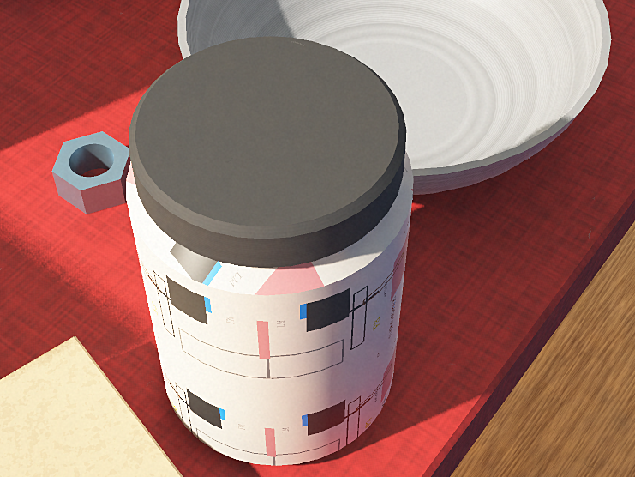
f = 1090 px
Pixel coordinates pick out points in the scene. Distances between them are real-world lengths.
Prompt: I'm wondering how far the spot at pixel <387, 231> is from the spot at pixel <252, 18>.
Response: 19.5 centimeters.

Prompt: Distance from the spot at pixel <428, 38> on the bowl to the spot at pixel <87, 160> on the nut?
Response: 14.9 centimeters.

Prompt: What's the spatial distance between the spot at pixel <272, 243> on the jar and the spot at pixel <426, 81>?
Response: 20.6 centimeters.

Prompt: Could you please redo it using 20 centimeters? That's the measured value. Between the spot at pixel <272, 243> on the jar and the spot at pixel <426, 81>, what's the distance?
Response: 20 centimeters.

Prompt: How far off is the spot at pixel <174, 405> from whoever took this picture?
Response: 33 centimeters.

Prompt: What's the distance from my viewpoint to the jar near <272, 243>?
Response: 24.5 centimeters.

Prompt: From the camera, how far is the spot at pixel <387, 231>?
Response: 26.5 centimeters.

